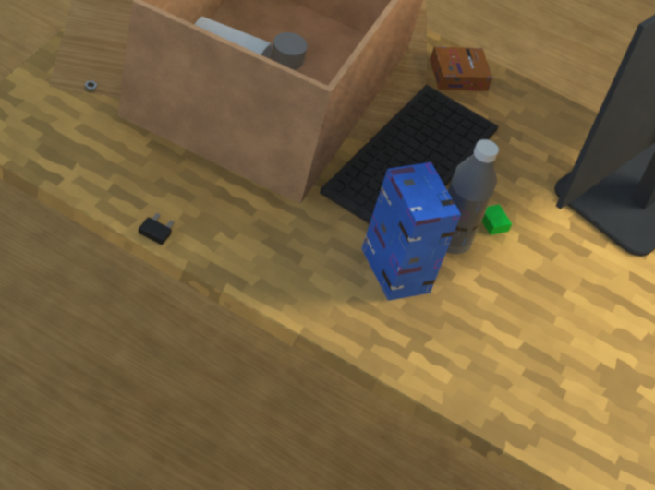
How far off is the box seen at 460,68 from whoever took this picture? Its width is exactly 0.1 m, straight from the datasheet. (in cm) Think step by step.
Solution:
Real size: about 10.0 cm (as stated)
Endpoints: (432, 67), (488, 69)
Size in the image = sqrt((488 - 432)^2 + (69 - 67)^2) = 56 px
Focal length: about 1480 px
Distance from the camera = focal length * real size / size in the image = 1480 * 10.0 / 56 = 264.3 cm
